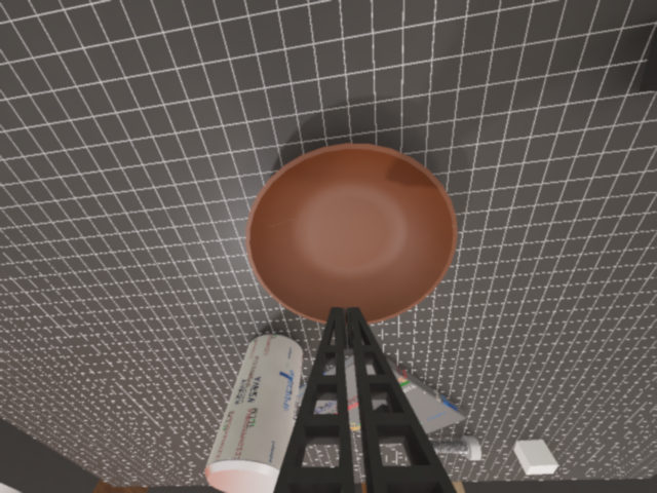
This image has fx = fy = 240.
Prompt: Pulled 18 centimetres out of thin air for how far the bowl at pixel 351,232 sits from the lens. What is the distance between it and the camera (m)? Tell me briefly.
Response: I'd estimate 0.21 m.

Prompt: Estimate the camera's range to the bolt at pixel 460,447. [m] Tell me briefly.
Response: It's 0.383 m away.

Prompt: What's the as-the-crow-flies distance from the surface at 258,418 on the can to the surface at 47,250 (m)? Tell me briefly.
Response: Just about 0.252 m.

